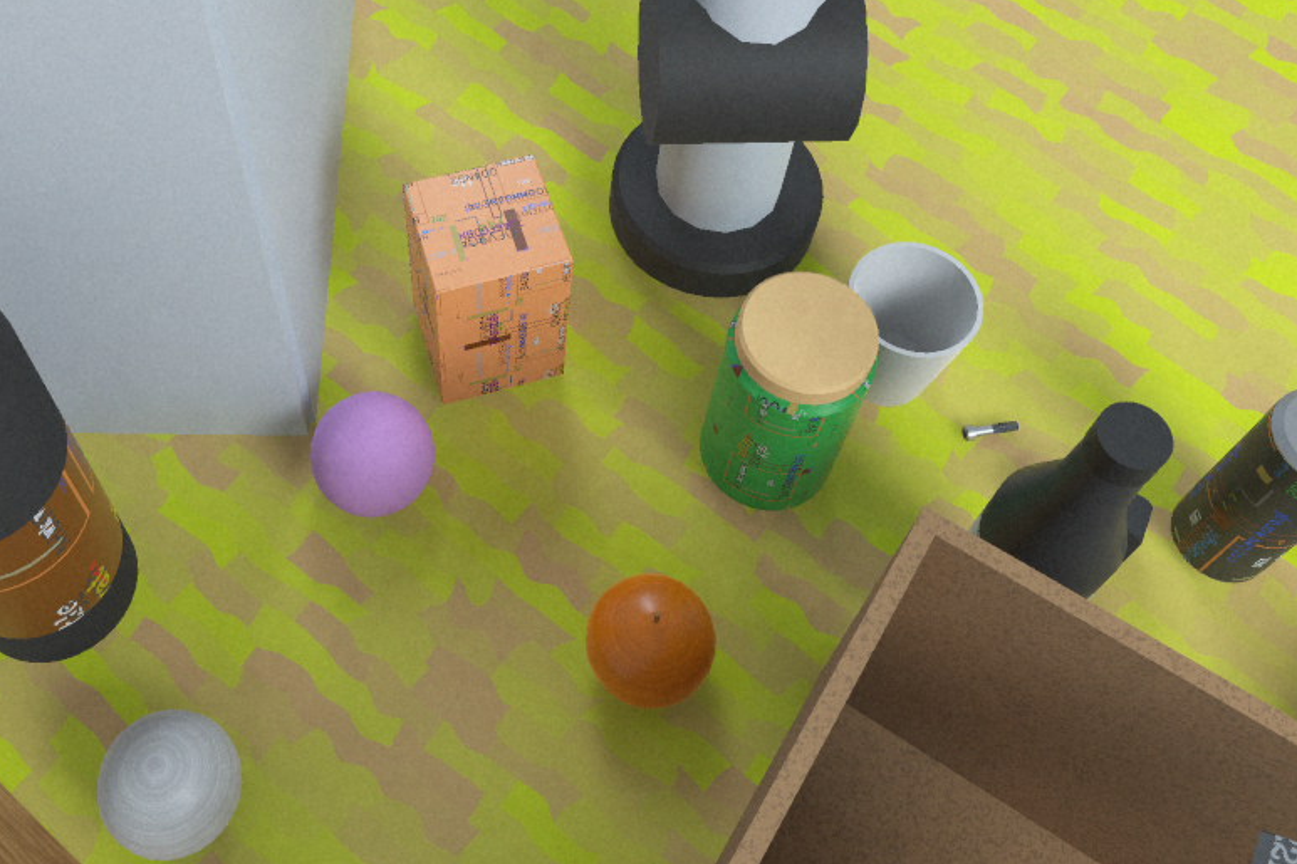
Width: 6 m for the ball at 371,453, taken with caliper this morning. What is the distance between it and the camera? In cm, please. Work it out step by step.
6 m can't be right, so I'll go by the picture.
Real size ≈ 6.4 cm
Edge pixels: (311, 454), (433, 454)
Apparent size = 433 − 311 = 122 px
Focal length ≈ 1460 px
Distance = focal length × real size / apparent size = 1460 × 6.4 / 122 = 76.6 cm
